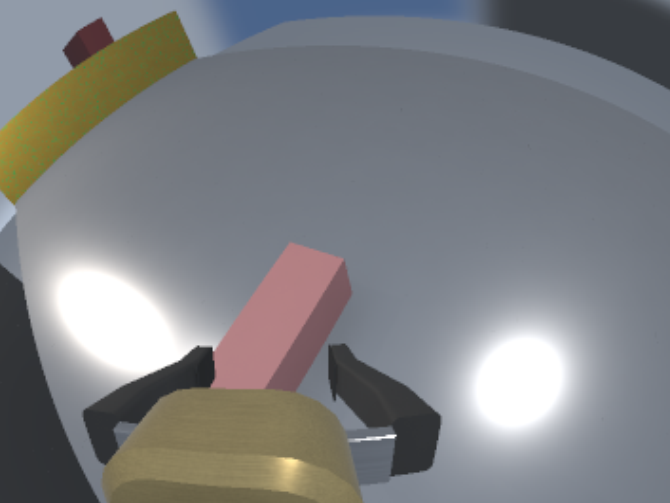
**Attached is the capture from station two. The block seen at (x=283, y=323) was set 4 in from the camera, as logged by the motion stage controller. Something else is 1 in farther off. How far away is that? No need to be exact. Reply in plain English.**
That comes to 5 in.

